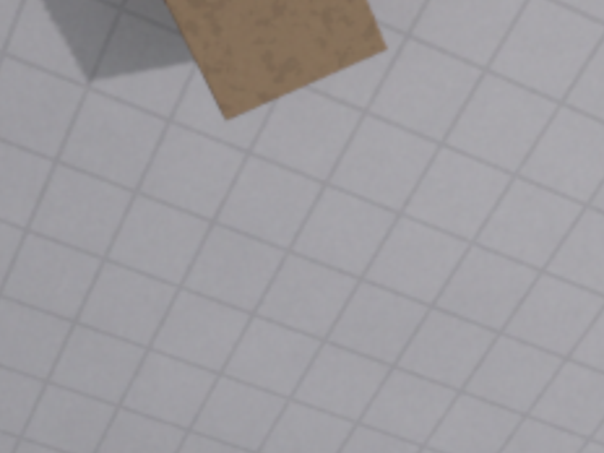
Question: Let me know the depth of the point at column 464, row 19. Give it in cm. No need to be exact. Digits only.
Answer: 42

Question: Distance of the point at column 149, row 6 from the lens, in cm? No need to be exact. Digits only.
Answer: 41

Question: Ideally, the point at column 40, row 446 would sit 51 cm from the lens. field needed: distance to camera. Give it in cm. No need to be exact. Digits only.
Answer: 49

